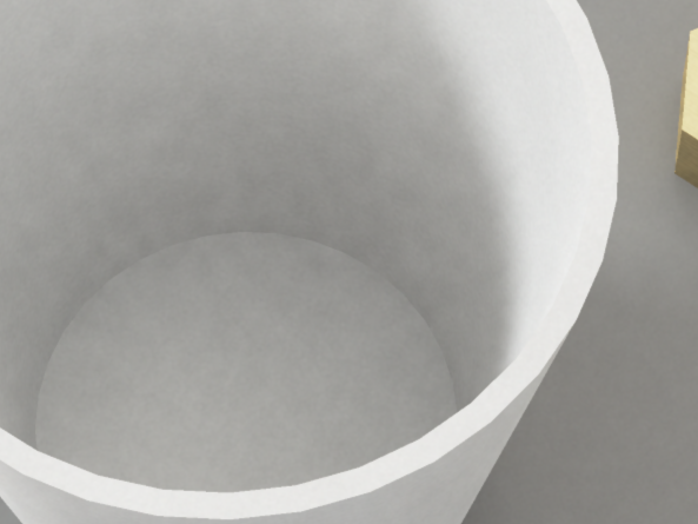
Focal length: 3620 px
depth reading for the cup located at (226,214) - 483 mm
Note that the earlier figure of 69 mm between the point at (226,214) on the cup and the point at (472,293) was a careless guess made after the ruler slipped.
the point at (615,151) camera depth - 402 mm
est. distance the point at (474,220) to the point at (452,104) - 17 mm
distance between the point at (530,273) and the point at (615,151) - 34 mm
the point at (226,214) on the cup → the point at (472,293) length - 40 mm
